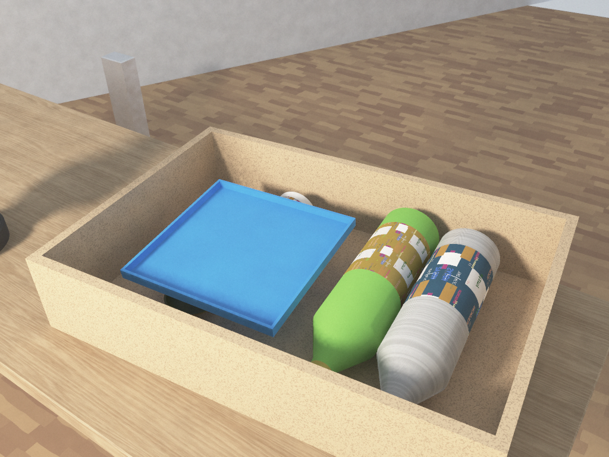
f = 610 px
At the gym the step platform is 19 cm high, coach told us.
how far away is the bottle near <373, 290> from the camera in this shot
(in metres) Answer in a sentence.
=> It's 0.754 m away.
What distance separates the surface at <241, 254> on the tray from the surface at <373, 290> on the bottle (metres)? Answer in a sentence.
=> That's roughly 0.195 m.
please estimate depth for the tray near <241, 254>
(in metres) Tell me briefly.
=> Close to 0.839 m.
